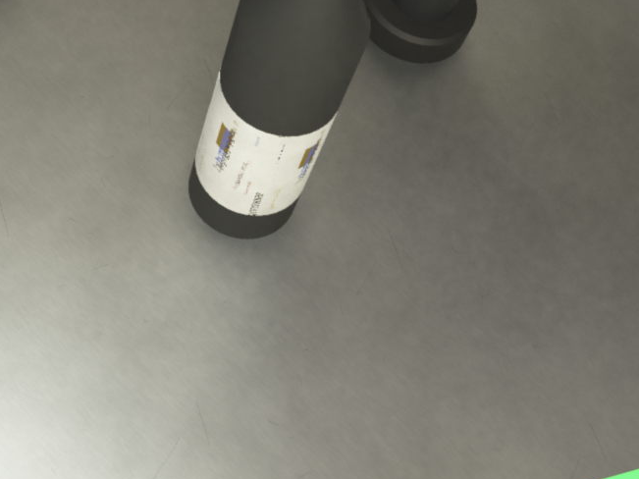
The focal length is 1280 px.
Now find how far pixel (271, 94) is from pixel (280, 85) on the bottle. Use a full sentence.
Measured in 3D, the distance from pixel (280, 85) on the bottle to pixel (271, 94) is 1.3 centimeters.
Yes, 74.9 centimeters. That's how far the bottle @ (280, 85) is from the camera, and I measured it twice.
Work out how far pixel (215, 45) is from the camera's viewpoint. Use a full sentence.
The camera sees pixel (215, 45) at a depth of 98.9 centimeters.
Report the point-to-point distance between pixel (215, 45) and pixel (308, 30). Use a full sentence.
A string stretched from pixel (215, 45) to pixel (308, 30) would measure 28.2 centimeters.
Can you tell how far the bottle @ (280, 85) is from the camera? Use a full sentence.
Measured from the camera, the bottle @ (280, 85) is 74.9 centimeters away.
